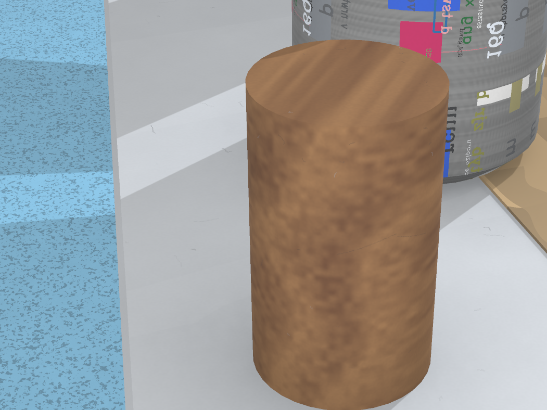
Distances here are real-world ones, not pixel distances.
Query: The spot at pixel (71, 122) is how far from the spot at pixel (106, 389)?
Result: 70.2 centimetres
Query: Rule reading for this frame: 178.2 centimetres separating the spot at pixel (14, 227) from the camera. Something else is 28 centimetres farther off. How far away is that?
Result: 206.2 centimetres
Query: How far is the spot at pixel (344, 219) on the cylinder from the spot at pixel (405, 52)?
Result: 4.9 centimetres
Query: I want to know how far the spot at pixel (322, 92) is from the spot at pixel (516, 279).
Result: 10.7 centimetres
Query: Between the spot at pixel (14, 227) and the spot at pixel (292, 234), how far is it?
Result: 155.1 centimetres
